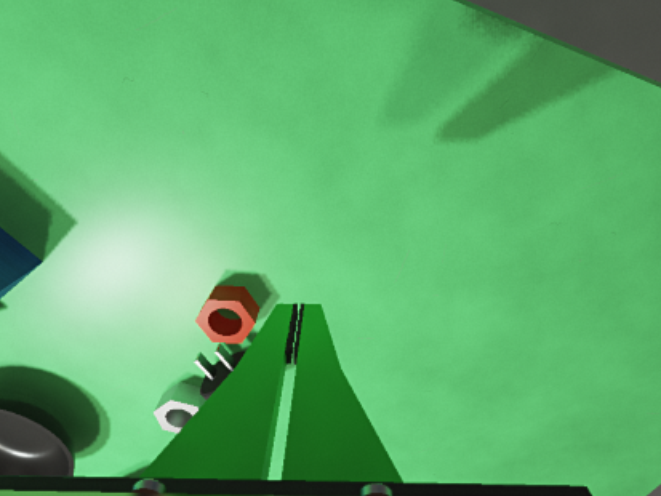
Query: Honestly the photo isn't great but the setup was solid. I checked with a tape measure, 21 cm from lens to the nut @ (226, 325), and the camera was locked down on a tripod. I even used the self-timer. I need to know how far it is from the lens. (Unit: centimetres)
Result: 21
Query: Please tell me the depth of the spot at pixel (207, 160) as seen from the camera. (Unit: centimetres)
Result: 17
